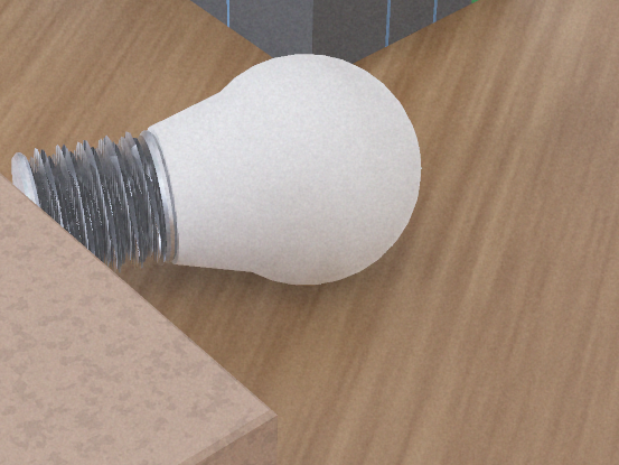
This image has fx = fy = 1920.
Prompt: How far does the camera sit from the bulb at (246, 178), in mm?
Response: 343

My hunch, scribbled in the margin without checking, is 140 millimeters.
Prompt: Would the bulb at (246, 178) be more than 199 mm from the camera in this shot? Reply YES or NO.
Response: YES.

